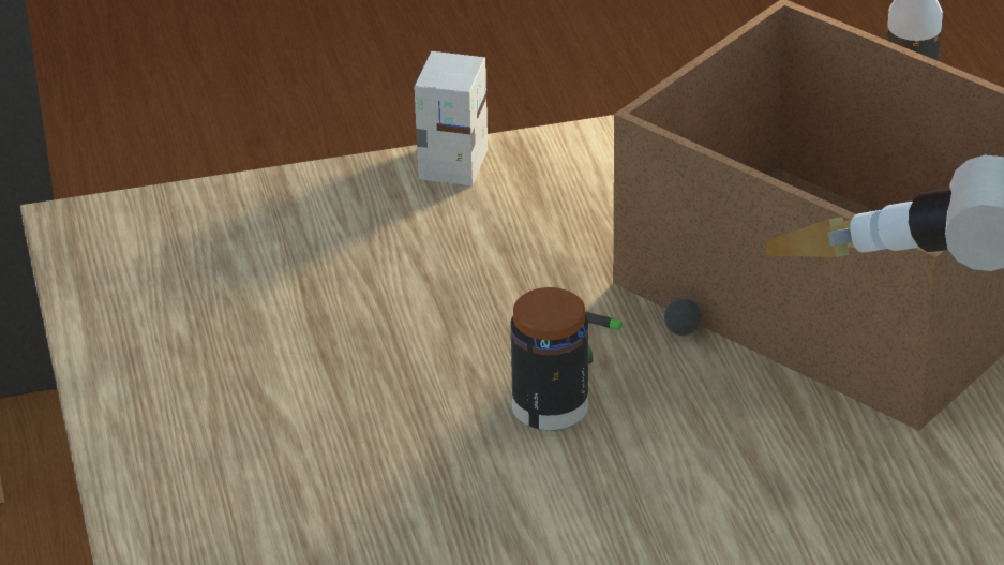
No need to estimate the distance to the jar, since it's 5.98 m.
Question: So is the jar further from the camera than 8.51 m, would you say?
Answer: no

